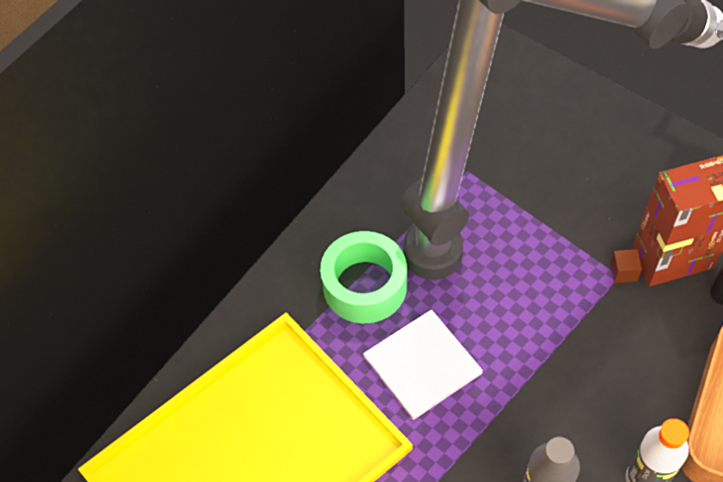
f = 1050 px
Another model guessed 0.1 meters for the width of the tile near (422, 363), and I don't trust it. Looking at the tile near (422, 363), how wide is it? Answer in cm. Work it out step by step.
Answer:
Depth ≈ 132.7 cm
Opposite edges: (388, 387), (456, 340)
Apparent size = √((456 - 388)² + (387 - 340)²) = 83 px
True size = depth · apparent size / focal length = 132.7 · 83 / 1050 = 10.5 cm
